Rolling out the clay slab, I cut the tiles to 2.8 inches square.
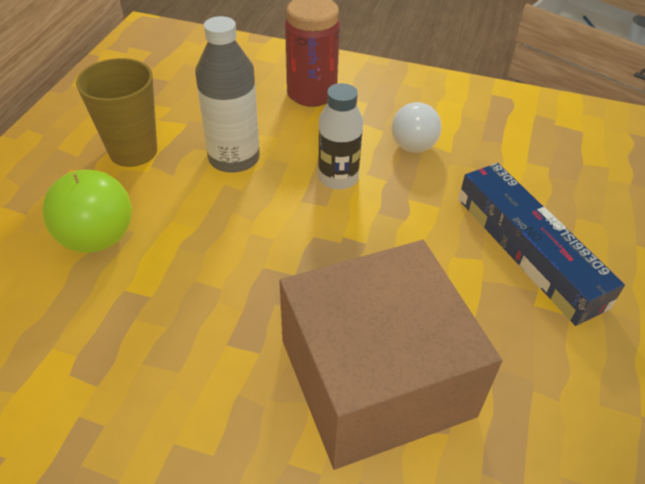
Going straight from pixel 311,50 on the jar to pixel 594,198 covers 14.1 inches.
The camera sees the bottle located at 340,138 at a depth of 25.2 inches.
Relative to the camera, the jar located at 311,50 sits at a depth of 28.7 inches.
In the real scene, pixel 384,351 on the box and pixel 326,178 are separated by 11.1 inches, point to point.
